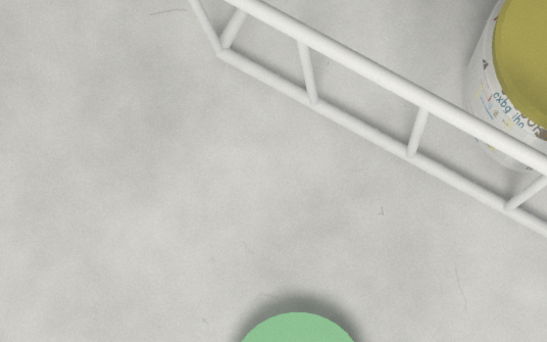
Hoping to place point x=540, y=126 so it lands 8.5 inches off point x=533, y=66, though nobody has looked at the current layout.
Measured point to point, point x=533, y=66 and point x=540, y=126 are 0.9 inches apart.
